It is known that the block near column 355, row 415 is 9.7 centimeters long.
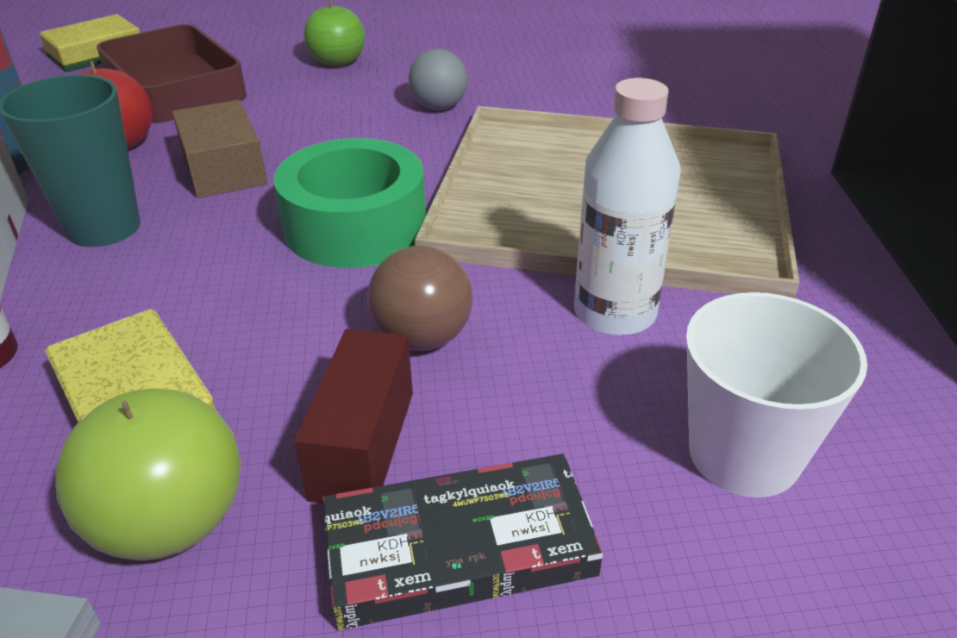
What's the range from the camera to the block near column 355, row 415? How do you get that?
Actual span = 9.7 cm (your figure)
Edges: (328, 495), (380, 333)
Apparent span = sqrt((380 - 328)**2 + (495 - 333)**2) = 170 px
Focal length ~ 830 px
Distance from the camera = focal length * actual span / apparent span = 830 * 9.7 / 170 = 47.4 cm
